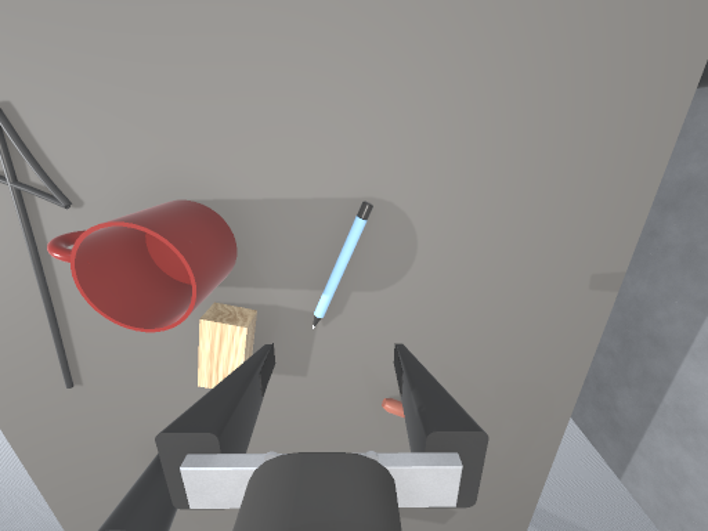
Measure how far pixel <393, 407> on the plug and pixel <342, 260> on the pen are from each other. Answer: approx. 186 millimetres
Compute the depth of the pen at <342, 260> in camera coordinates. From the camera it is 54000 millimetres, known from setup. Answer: 54000 millimetres can't be right. It looks like about 275 millimetres.
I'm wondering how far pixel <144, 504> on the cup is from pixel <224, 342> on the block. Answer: approx. 212 millimetres
